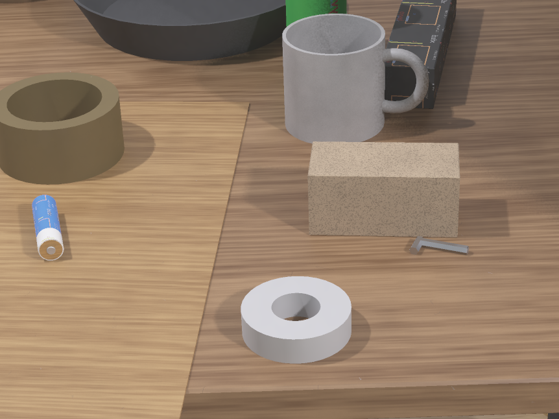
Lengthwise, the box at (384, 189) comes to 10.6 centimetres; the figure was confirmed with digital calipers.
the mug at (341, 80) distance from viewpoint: 109.6 centimetres
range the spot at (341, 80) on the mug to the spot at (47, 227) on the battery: 26.5 centimetres
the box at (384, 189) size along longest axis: 10.6 centimetres
